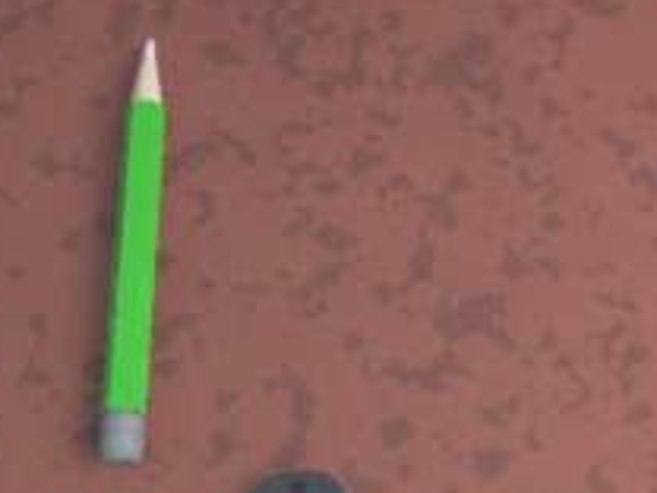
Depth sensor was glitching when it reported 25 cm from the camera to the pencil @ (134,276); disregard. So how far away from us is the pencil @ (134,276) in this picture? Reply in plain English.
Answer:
That's 27 cm.
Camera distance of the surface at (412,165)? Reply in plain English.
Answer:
29 cm.
